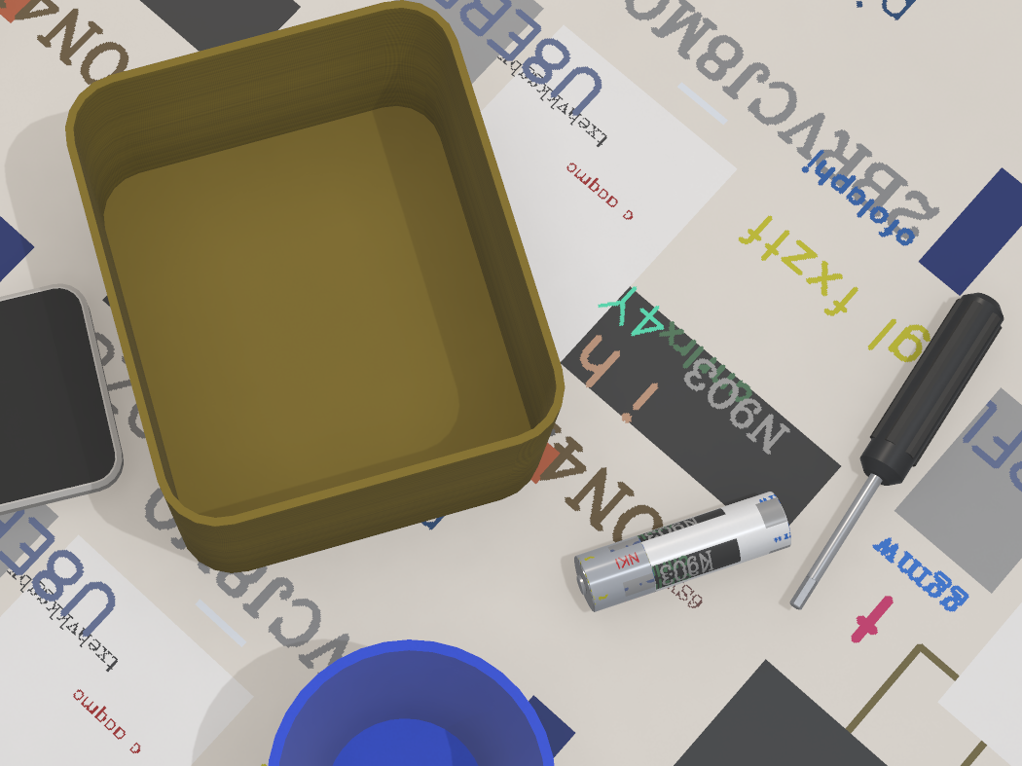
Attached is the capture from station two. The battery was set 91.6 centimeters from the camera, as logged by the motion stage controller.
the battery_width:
2.4 centimeters
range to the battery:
91.6 centimeters
